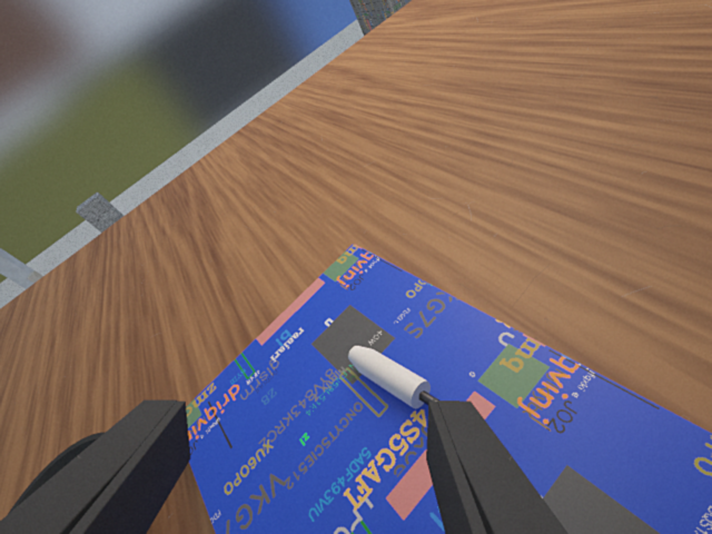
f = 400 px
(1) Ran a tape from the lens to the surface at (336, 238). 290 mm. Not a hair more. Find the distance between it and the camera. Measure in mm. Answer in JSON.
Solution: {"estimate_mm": 290}
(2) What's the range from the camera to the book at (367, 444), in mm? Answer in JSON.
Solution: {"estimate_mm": 164}
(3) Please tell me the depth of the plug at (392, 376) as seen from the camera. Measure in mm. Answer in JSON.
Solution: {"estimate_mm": 166}
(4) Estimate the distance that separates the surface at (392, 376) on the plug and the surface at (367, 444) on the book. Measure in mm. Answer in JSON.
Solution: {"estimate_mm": 30}
